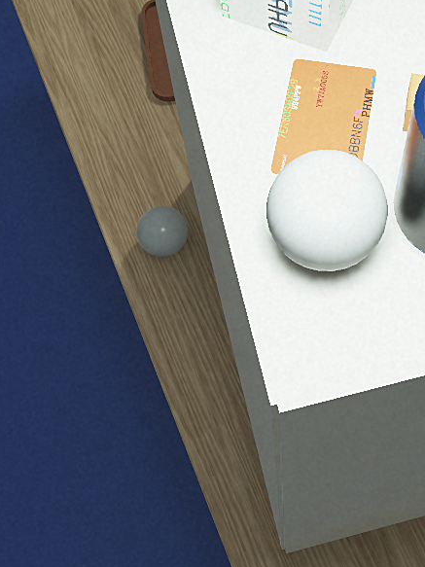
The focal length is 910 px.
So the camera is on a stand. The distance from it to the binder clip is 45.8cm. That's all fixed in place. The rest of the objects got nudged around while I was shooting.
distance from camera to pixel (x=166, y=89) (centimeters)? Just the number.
131.2
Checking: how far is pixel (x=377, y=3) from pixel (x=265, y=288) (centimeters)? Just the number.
21.7
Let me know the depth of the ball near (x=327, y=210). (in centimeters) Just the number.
46.4
